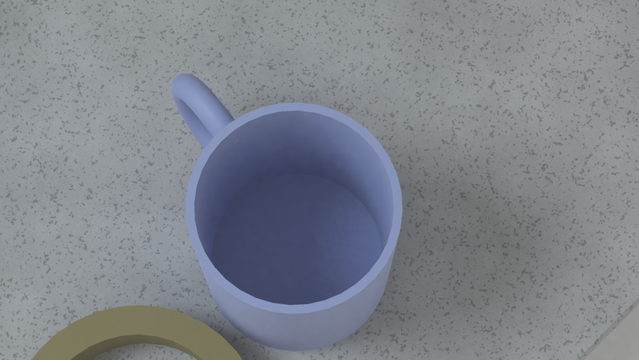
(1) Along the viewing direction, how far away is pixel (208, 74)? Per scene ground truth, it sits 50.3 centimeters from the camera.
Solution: 50.3 centimeters
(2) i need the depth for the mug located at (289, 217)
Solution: 48.7 centimeters
